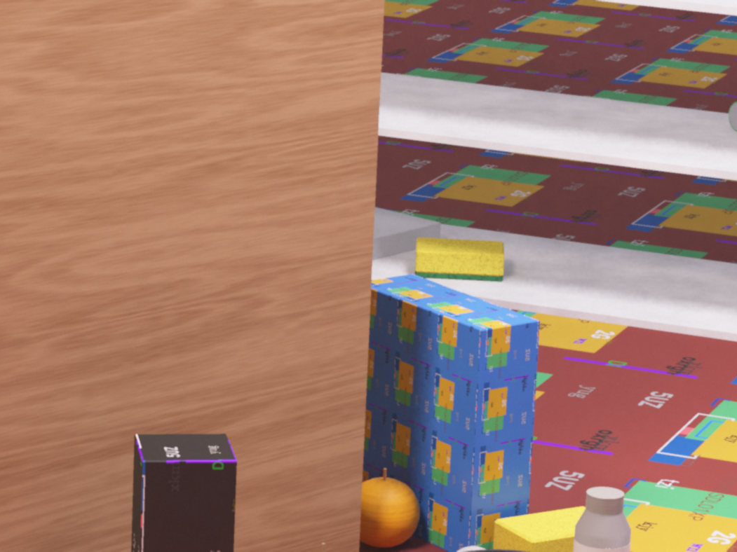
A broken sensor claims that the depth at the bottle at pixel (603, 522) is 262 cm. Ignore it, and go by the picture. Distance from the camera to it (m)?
2.59 m
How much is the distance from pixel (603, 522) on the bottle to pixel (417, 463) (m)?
0.23 m
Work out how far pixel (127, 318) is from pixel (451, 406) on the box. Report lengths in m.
0.38 m
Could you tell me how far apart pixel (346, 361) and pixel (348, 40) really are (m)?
0.26 m
